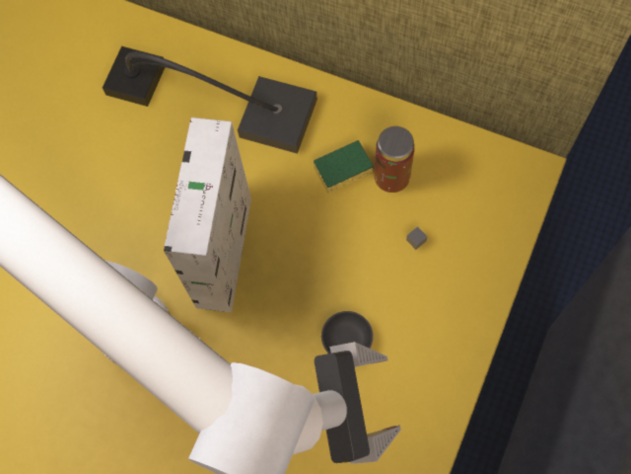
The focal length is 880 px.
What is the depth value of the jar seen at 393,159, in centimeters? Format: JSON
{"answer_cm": 137.8}
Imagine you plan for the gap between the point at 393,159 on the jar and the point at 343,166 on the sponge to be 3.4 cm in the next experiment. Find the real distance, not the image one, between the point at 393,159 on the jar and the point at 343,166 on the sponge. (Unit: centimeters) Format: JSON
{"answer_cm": 13.2}
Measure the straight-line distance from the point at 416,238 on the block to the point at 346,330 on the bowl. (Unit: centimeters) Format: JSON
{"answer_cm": 19}
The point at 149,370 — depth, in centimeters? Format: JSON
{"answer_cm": 84.5}
